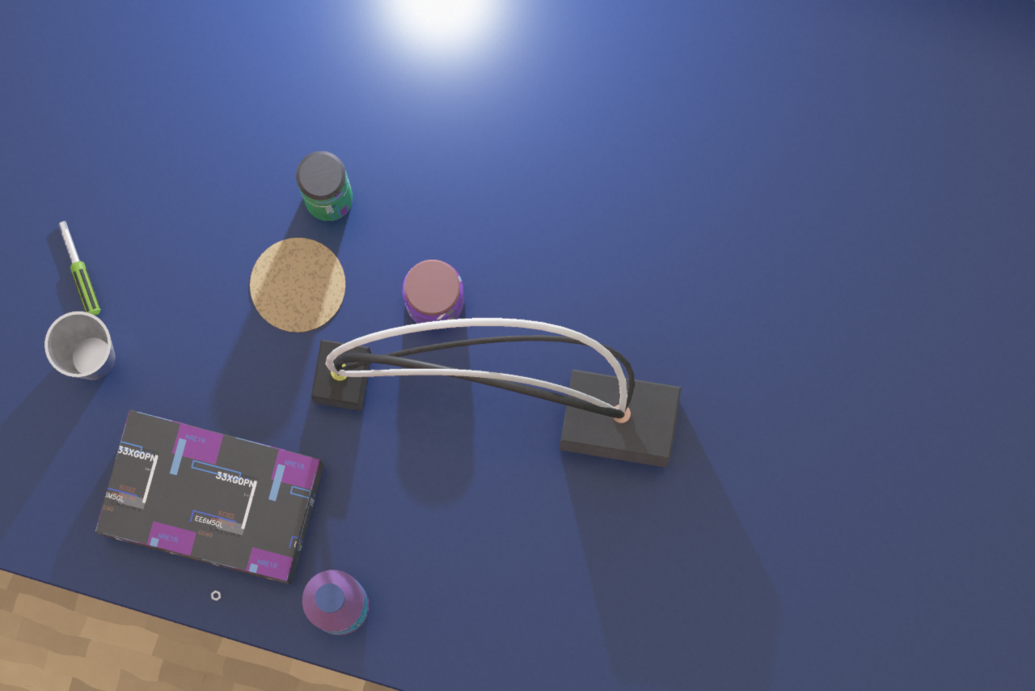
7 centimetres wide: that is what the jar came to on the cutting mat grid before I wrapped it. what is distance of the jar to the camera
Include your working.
True size = 7.0 cm (your figure)
Edge pixels: (402, 294), (462, 287)
Size in the image = sqrt((462 - 402)^2 + (294 - 287)^2) = 60 px
Focal length ≈ 2960 px
Distance = focal length * true size / size in the image = 2960 * 7.0 / 60 = 345.3 cm
